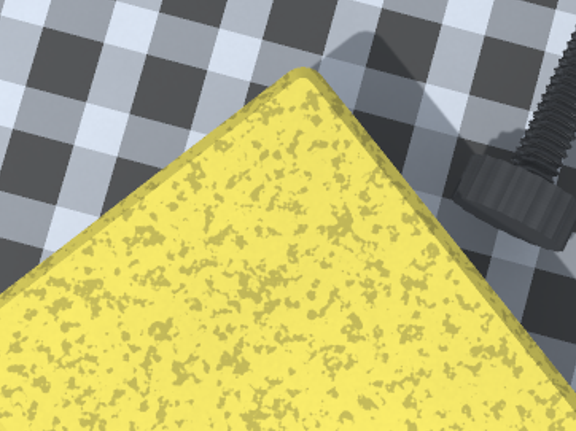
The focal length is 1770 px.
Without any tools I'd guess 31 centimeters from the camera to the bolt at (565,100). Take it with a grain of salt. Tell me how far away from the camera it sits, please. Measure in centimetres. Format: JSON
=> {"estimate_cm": 27.1}
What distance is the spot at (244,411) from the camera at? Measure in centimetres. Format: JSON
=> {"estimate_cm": 25.3}
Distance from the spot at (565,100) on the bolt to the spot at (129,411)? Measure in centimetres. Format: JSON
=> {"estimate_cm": 8.1}
